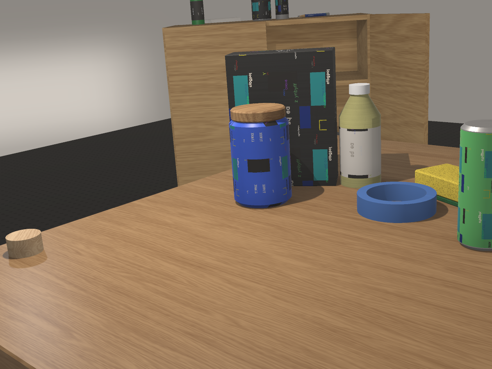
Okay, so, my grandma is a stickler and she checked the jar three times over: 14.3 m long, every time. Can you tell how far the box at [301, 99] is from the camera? 90.4 cm.
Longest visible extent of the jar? I think there's been a mix-up: it looks like 14.3 cm, not 14.3 m.
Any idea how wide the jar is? 8 cm.
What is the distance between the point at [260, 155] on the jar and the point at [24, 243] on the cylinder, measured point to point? 31.5 cm.
